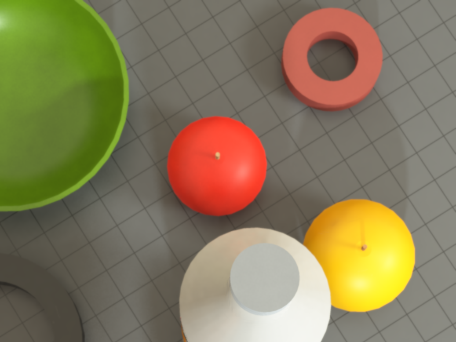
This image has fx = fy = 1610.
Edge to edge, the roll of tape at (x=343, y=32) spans 61 mm.
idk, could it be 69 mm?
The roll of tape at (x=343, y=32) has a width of 61 mm.
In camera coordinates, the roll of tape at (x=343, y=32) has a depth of 998 mm.
